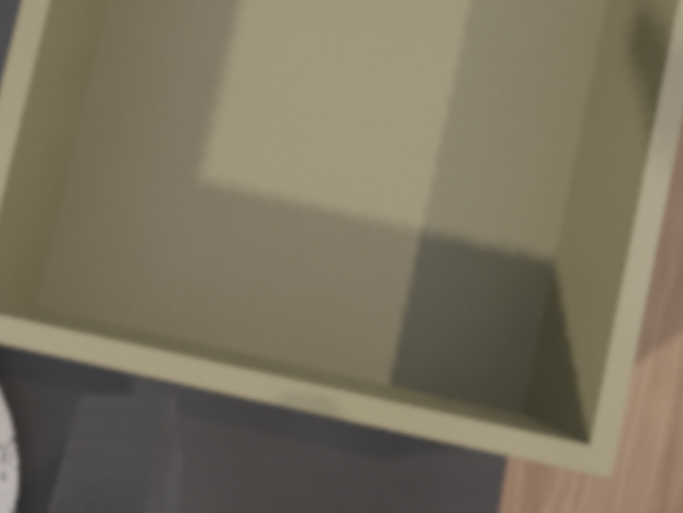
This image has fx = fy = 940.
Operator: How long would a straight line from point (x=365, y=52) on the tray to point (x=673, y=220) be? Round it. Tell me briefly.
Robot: Around 8 centimetres.
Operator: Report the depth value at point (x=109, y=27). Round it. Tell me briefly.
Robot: About 21 centimetres from the camera.
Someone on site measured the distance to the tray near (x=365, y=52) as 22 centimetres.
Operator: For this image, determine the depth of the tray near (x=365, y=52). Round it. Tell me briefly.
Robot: Using the given value, 22 centimetres.
